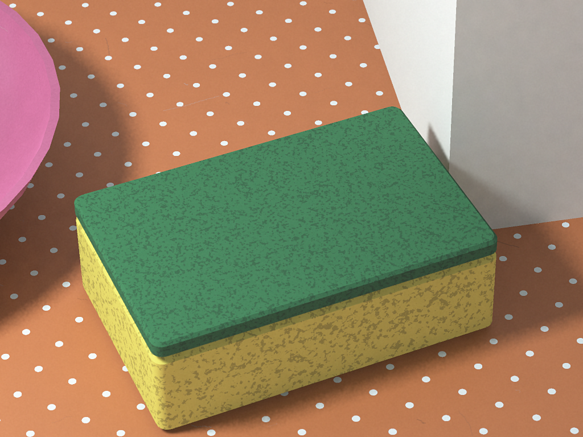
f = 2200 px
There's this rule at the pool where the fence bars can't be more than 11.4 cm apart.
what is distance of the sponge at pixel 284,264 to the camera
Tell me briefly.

Estimated at 65.1 cm.

